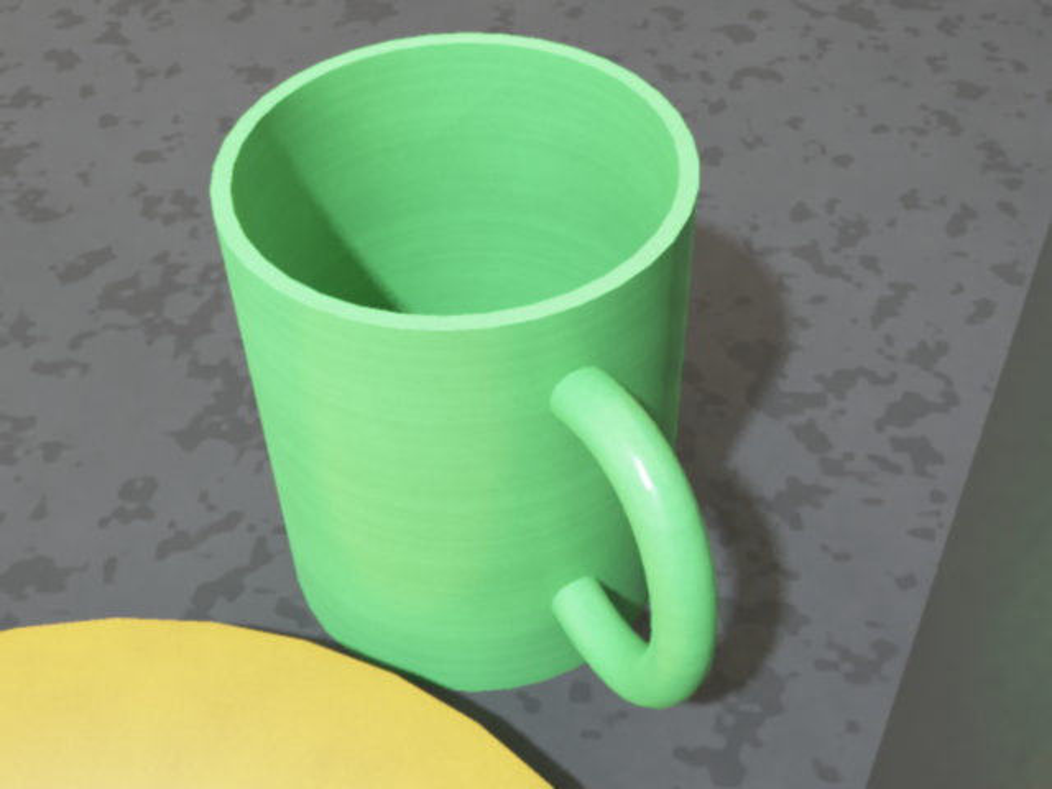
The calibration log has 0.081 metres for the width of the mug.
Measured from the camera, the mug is 0.232 metres away.
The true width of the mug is 0.081 metres.
